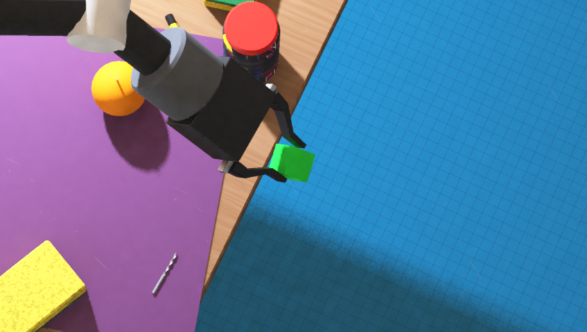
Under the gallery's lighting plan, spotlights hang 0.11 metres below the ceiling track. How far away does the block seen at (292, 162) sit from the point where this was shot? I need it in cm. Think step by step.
True size ~ 3.8 cm
Edges: (273, 157), (310, 168)
Size in pixels = sqrt((310 - 273)**2 + (168 - 157)**2) = 39 px
Focal length ~ 1770 px
Distance = focal length * true size / size in pixels = 1770 * 3.8 / 39 = 172.5 cm
